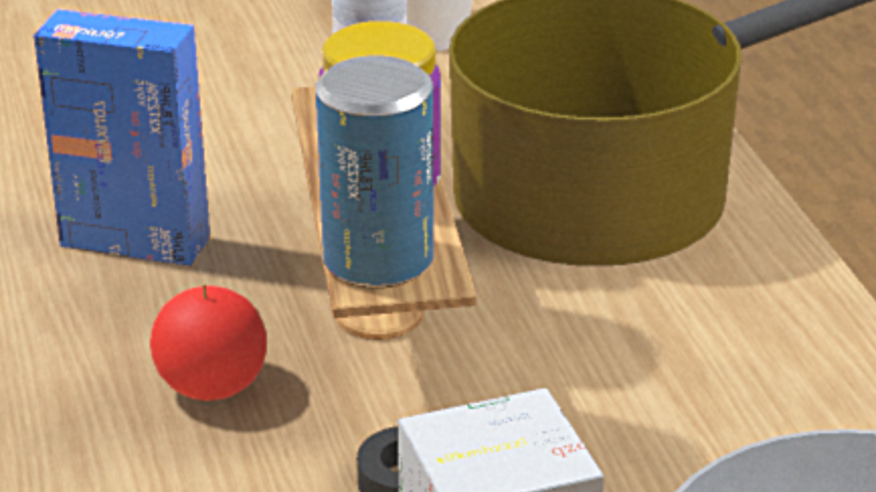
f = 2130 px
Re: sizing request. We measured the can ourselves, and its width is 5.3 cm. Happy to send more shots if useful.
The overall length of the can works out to 11.1 cm.
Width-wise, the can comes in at 5.3 cm.
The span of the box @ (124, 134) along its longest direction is 14.1 cm.
